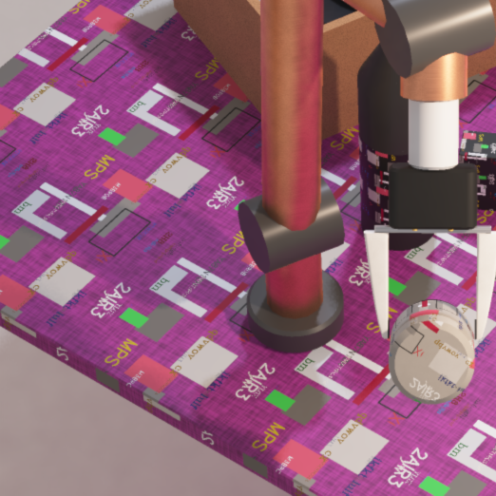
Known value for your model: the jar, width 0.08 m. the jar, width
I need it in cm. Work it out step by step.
Real size = 8.0 cm (your figure)
So the width is 8.0 cm.
